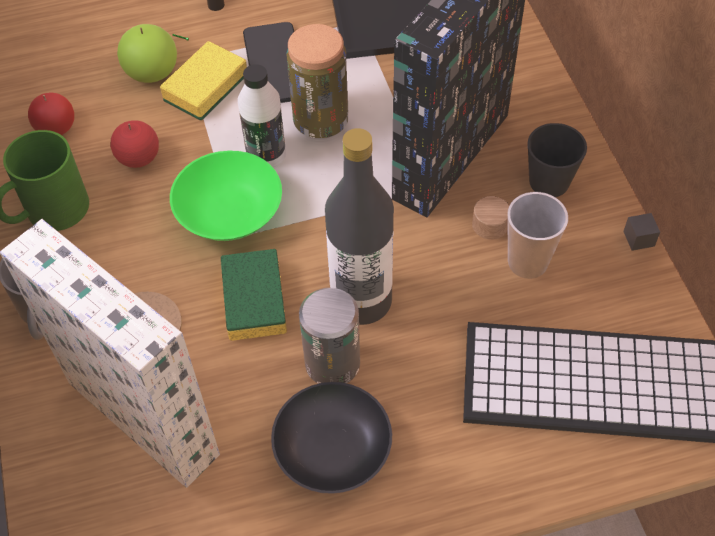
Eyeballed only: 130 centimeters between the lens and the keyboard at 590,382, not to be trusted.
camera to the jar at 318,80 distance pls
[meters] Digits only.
1.344

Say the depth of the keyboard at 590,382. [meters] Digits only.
1.209

